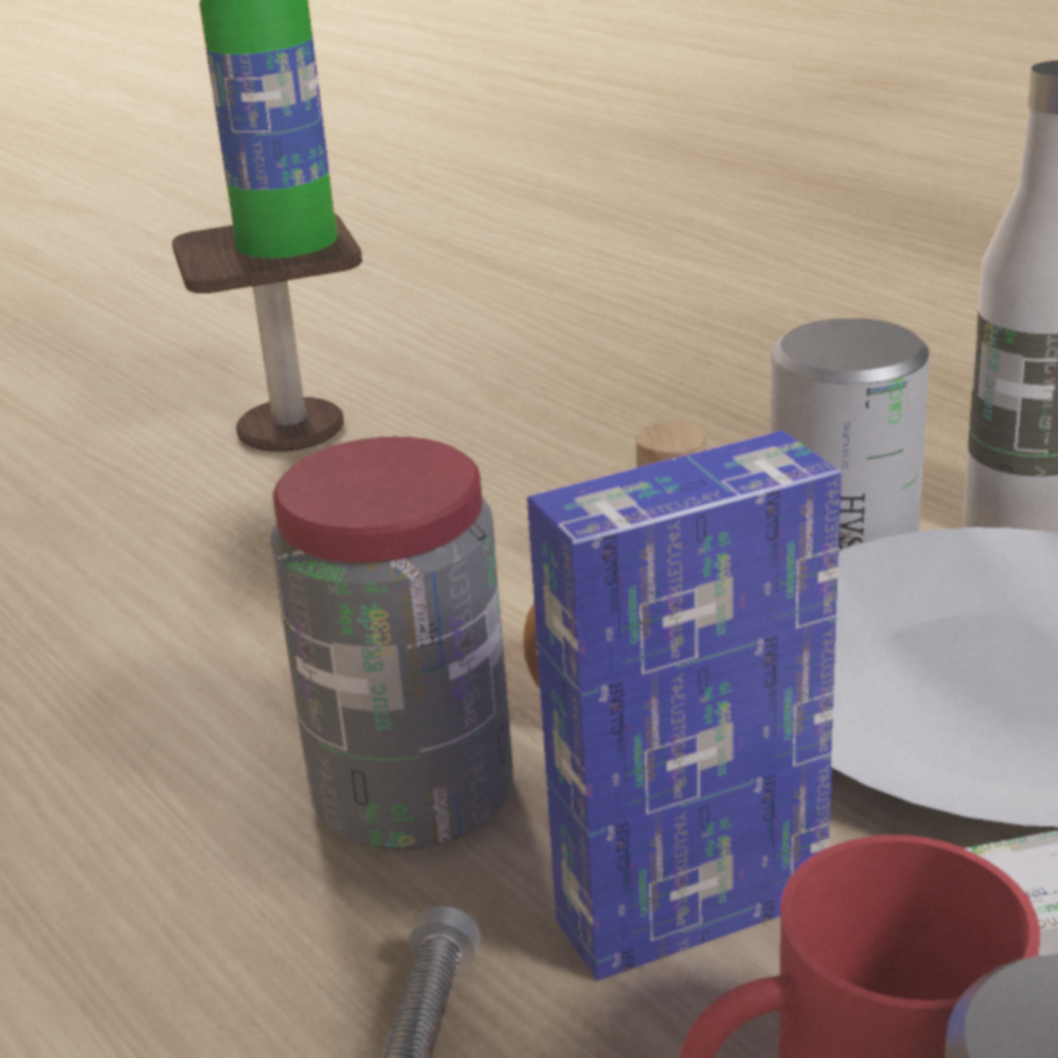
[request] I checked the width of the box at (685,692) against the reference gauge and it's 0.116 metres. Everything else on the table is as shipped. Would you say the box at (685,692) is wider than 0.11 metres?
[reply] Yep.
